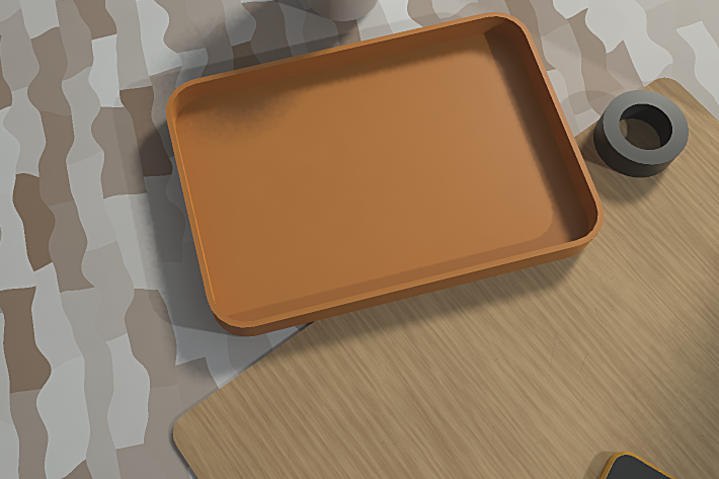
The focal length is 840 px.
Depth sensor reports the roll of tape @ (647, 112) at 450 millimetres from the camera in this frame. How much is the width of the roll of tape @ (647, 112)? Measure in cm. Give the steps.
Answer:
Depth ≈ 45.0 cm (given)
Opposite edges: (605, 110), (675, 157)
Span in pixels = √((675 - 605)² + (157 - 110)²) = 84 px
Physical span = depth · span in pixels / focal length = 45.0 · 84 / 840 = 4.5 cm
